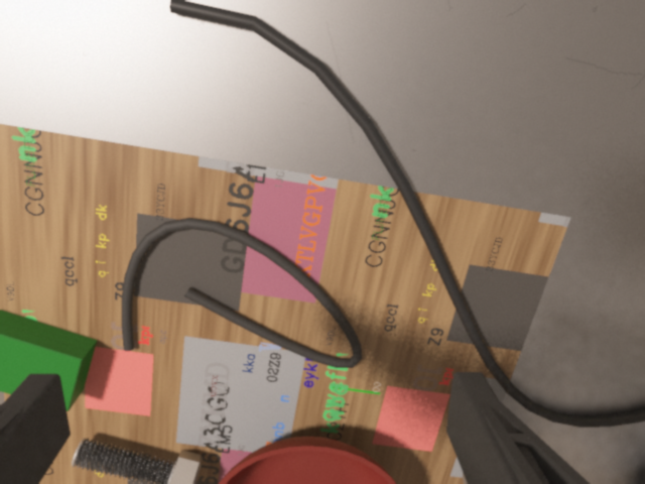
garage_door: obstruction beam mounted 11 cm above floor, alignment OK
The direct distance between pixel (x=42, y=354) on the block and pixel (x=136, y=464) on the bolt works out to 8 cm.
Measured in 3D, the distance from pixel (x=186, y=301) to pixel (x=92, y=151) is 9 cm.
